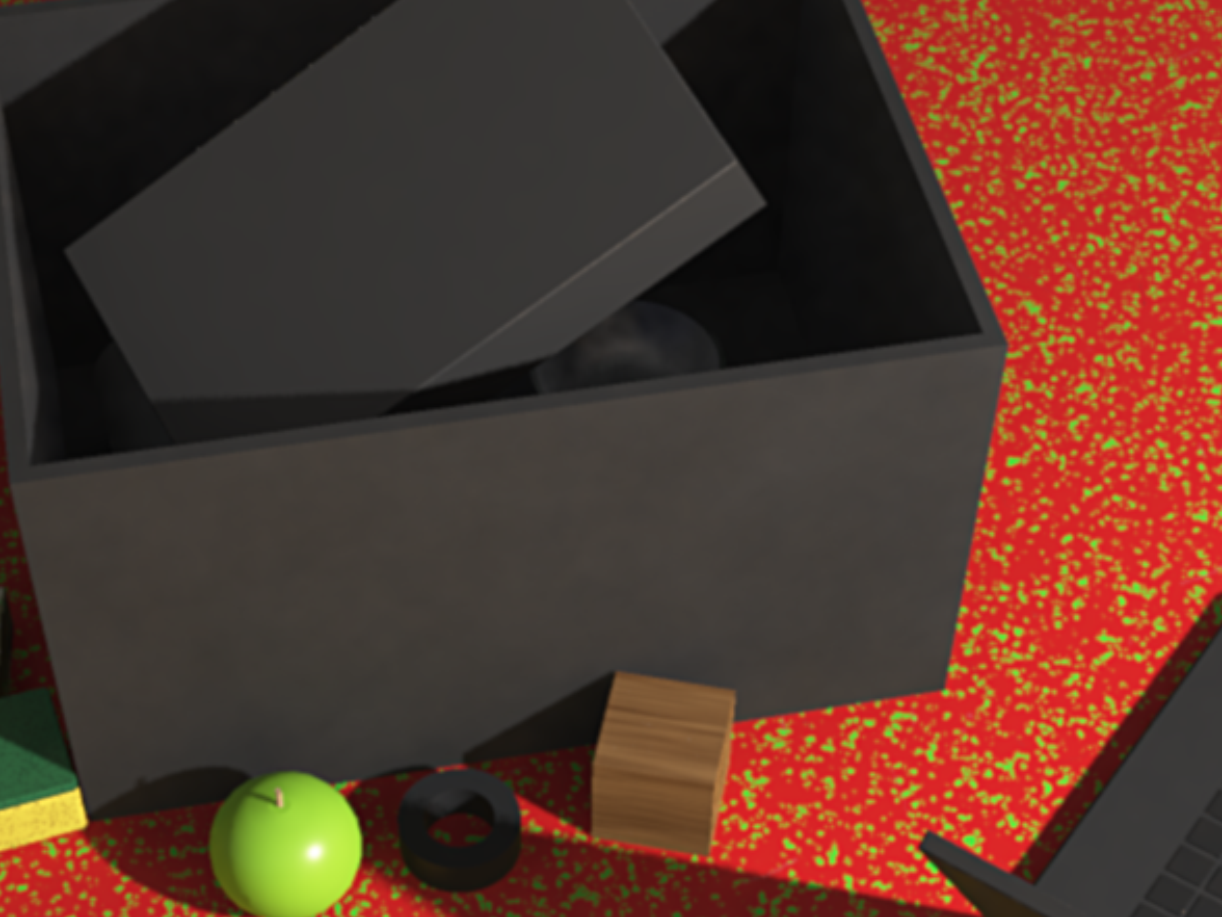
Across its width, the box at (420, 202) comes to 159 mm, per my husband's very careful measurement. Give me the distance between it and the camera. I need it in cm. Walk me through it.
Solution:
True span ≈ 15.9 cm (from the question)
Edge pixels: (299, 76), (514, 380)
Span in pixels = √((514 - 299)² + (380 - 76)²) = 372 px
Focal length ≈ 2650 px
Distance = focal length · true span / span in pixels = 2650 · 15.9 / 372 = 113.3 cm
